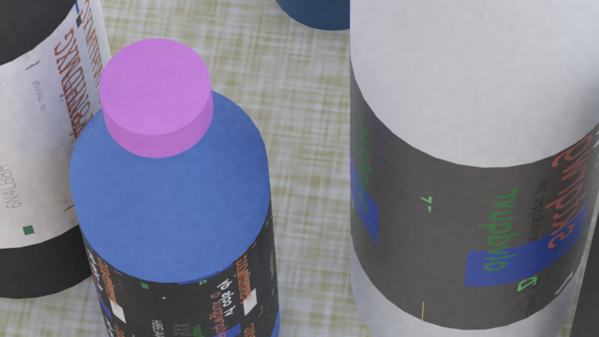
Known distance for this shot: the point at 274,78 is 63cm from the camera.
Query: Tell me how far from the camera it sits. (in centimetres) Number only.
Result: 63
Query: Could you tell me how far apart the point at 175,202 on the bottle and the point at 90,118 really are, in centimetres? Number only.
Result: 6
